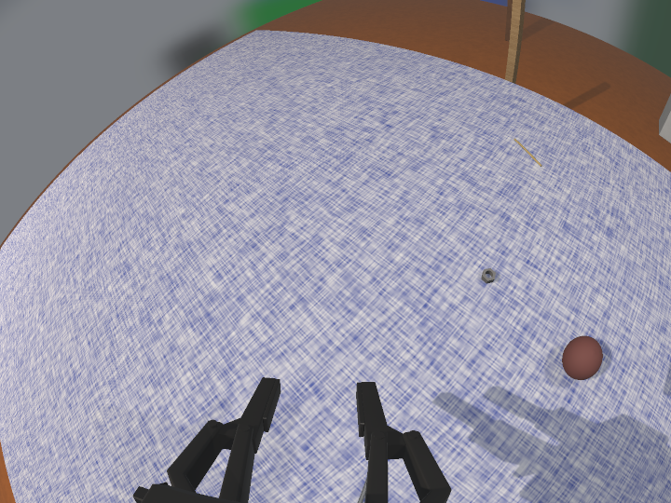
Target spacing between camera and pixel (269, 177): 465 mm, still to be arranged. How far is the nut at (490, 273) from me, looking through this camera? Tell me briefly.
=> Roughly 282 mm from the viewpoint.
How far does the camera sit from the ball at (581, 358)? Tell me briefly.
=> 189 mm or so.
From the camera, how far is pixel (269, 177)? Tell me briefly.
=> Somewhere near 422 mm.
